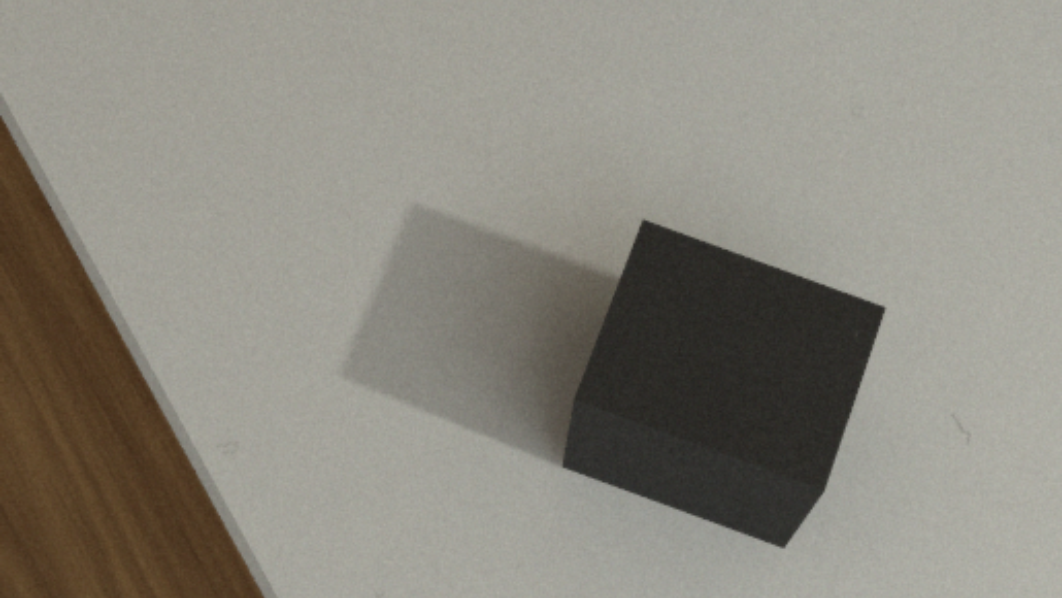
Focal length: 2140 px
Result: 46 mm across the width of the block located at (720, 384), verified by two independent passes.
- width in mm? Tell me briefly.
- 46 mm
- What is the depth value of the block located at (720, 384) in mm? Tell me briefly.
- The camera is 379 mm from the block located at (720, 384).
